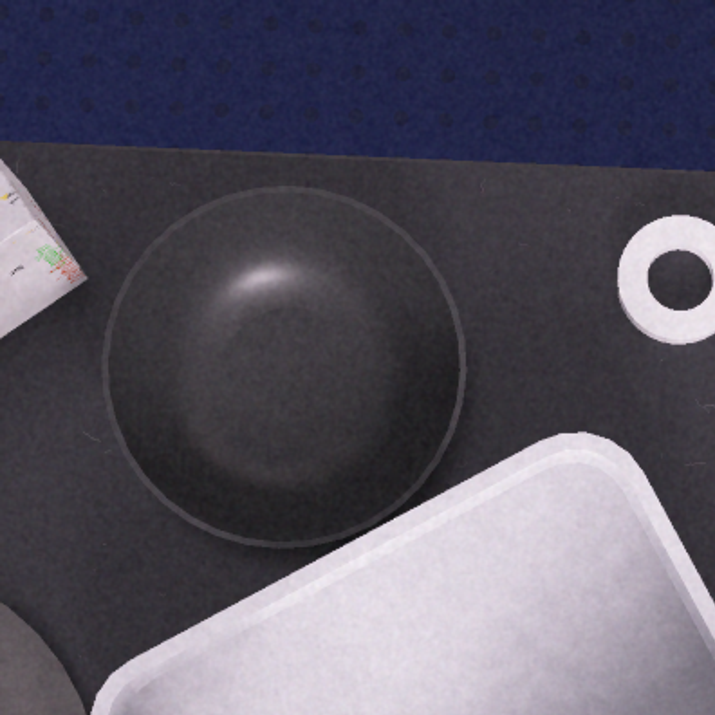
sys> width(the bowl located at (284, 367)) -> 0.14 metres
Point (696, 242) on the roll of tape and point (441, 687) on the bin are 0.2 metres apart.
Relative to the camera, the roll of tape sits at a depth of 1.53 metres.
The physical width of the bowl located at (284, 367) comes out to 0.14 metres.
